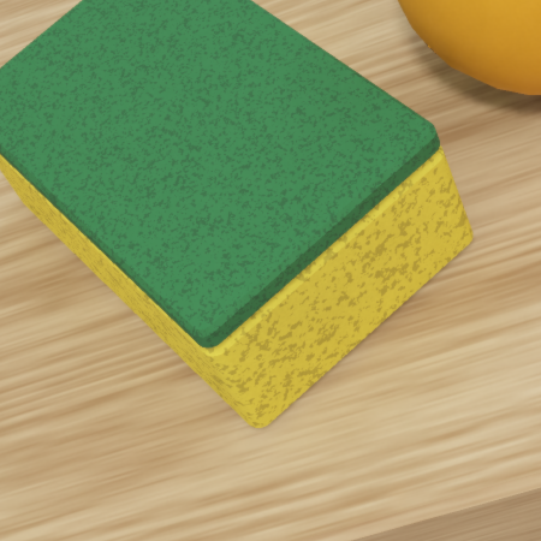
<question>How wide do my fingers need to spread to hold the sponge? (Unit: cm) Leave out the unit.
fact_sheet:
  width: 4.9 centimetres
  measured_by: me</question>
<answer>4.9</answer>
